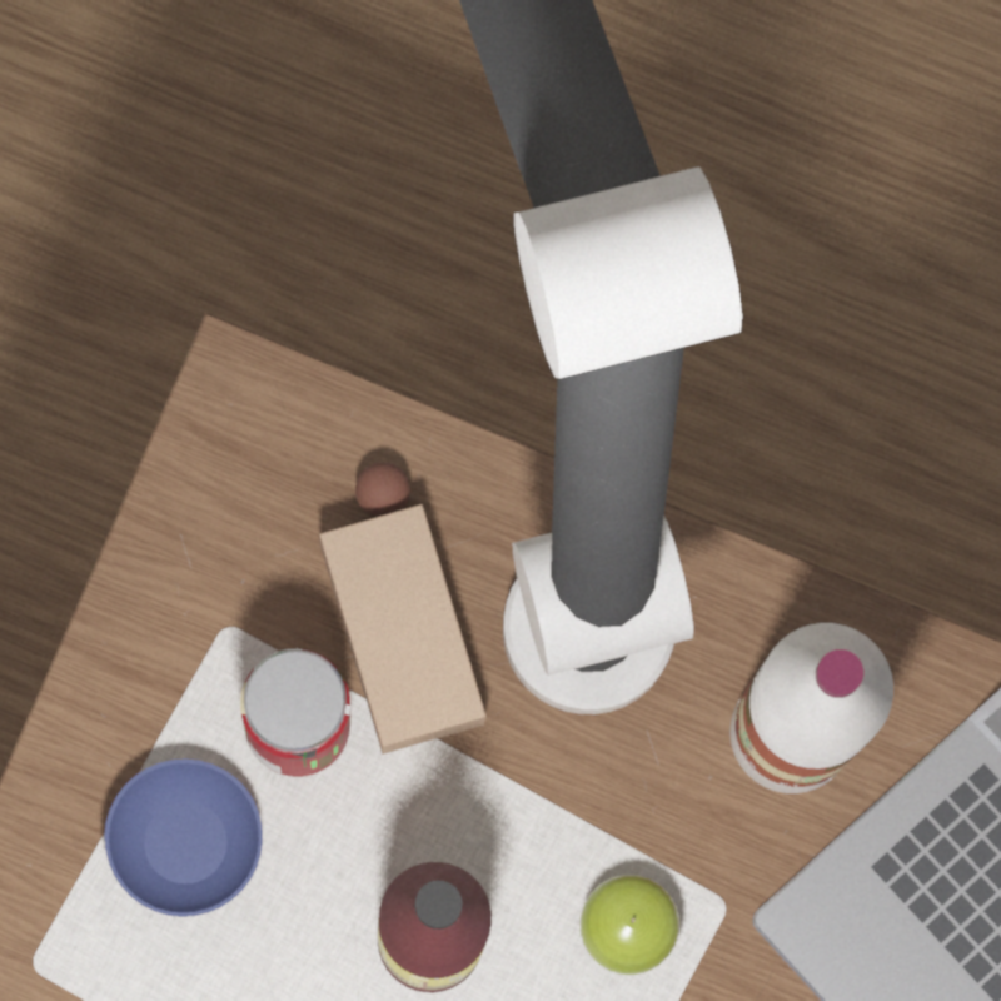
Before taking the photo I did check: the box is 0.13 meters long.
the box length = 0.13 meters
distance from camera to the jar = 2.3 meters
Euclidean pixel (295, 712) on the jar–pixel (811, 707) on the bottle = 0.29 meters
